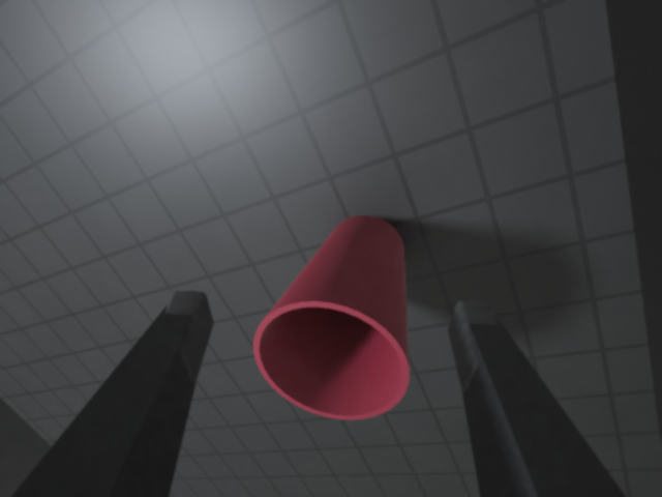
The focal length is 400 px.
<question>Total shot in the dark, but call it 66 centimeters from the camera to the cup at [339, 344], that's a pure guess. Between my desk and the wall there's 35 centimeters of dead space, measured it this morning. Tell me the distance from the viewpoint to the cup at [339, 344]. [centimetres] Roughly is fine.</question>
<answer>25 centimeters</answer>
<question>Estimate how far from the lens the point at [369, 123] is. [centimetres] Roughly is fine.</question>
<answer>24 centimeters</answer>
